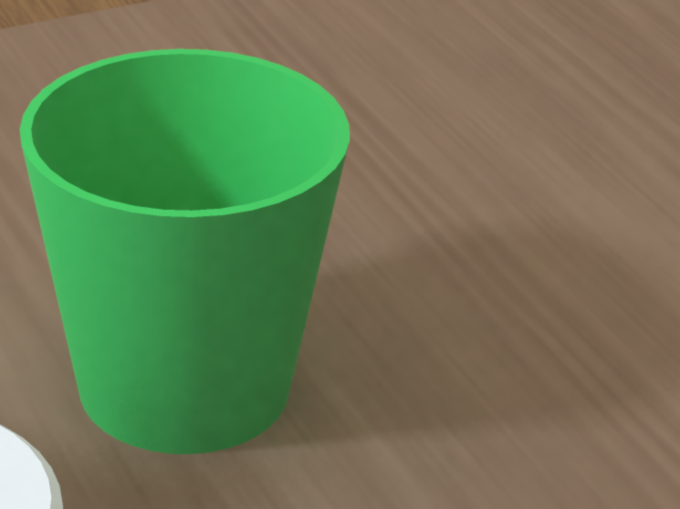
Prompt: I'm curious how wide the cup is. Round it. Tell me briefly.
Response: About 8 centimetres across.

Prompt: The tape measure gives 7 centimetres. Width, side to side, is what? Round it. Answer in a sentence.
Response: You said it's 7 centimetres.

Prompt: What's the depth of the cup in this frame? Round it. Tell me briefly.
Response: 45 centimetres.

